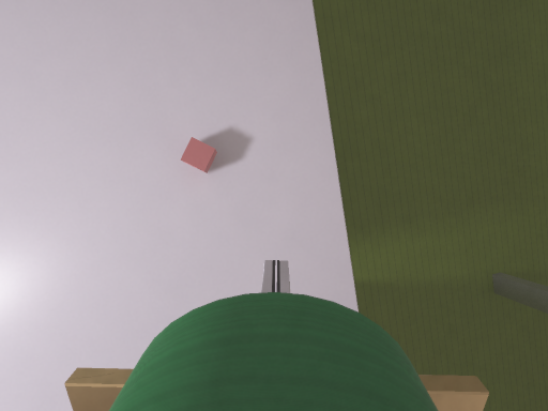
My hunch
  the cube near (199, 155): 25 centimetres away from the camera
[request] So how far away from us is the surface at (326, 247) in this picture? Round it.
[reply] 38 centimetres
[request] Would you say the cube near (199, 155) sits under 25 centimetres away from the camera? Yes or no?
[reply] no
